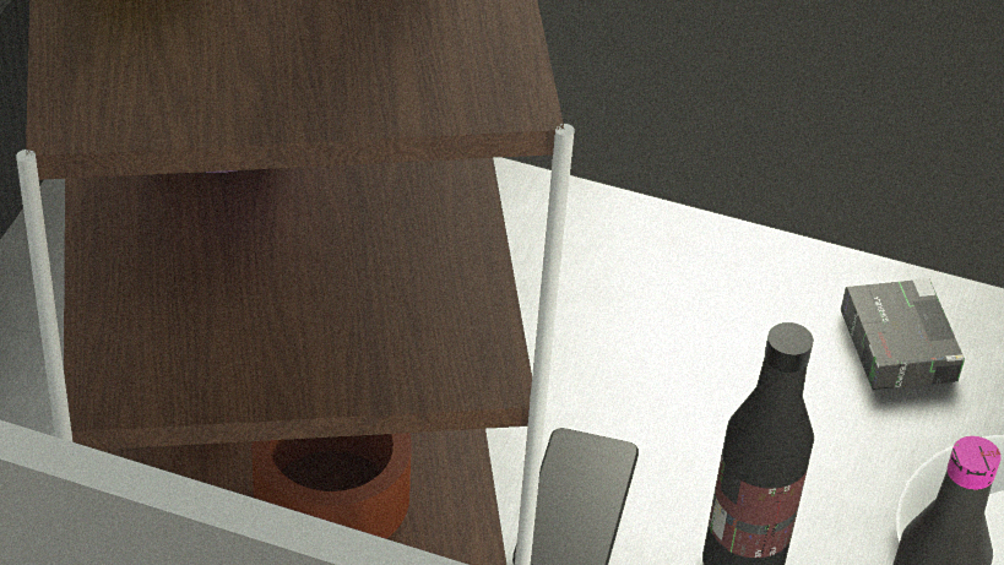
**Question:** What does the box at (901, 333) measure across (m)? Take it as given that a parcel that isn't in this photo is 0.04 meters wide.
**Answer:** 0.08

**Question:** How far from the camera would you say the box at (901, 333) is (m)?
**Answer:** 1.78

